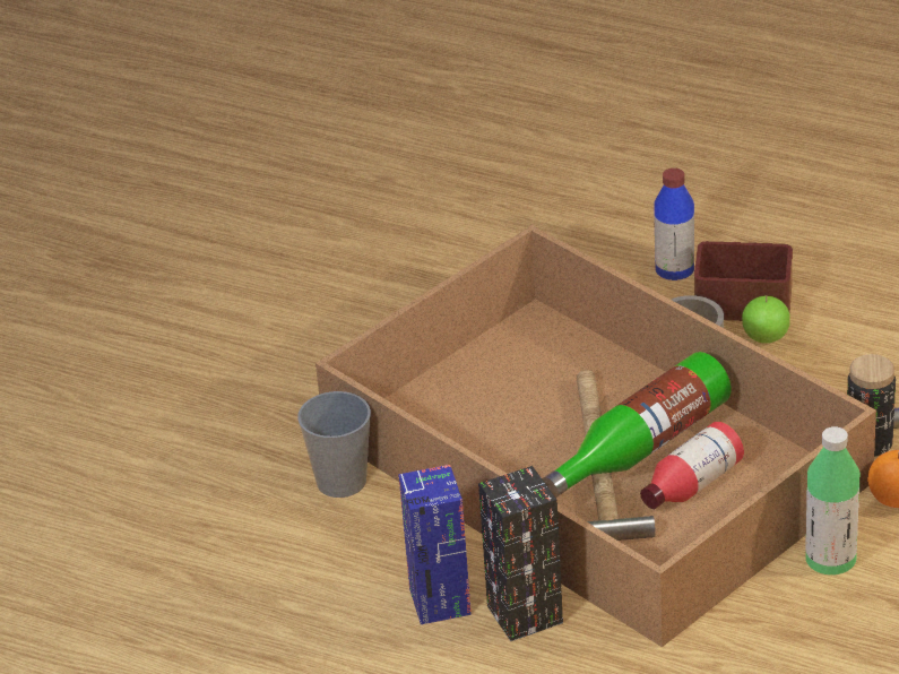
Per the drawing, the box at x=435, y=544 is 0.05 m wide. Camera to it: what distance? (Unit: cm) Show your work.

True size = 5.0 cm (as stated)
Endpoints: (406, 547), (465, 542)
Size in the image = √((465 − 406)² + (547 − 542)²) = 59 px
Focal length ≈ 2870 px
Depth = focal length × true size / size in the image = 2870 × 5.0 / 59 = 243.2 cm
